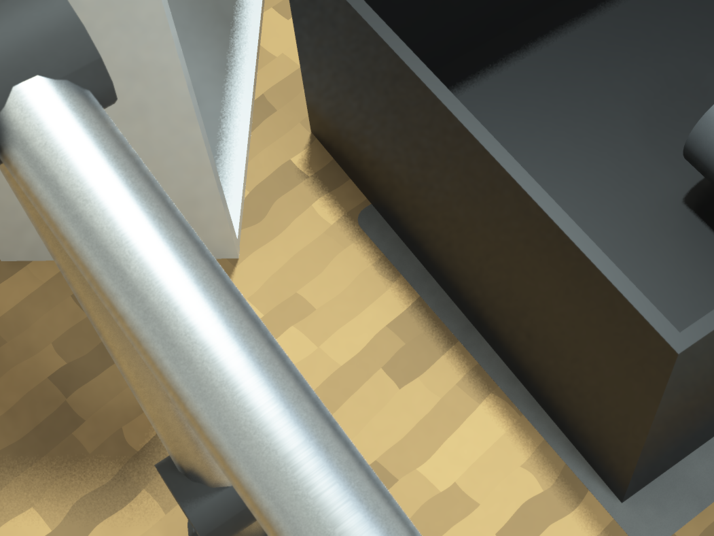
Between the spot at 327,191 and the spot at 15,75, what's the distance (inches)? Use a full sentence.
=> The vector from the spot at 327,191 to the spot at 15,75 has a length of 18.5 inches.
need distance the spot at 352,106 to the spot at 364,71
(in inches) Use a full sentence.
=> A straight line from the spot at 352,106 to the spot at 364,71 would be 2.5 inches long.
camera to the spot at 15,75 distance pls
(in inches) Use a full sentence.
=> Measured from the camera, the spot at 15,75 is 17.7 inches away.
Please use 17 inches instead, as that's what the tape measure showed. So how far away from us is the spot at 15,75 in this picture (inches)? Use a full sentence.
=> The spot at 15,75 is at a depth of 17 inches.
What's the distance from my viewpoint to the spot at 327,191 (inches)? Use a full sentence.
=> In camera coordinates, the spot at 327,191 has a depth of 34.2 inches.
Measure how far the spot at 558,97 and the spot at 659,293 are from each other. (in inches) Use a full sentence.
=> The Euclidean distance from the spot at 558,97 to the spot at 659,293 measures 7.7 inches.
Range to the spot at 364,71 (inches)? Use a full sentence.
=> The range from the camera to the spot at 364,71 is 28.4 inches.
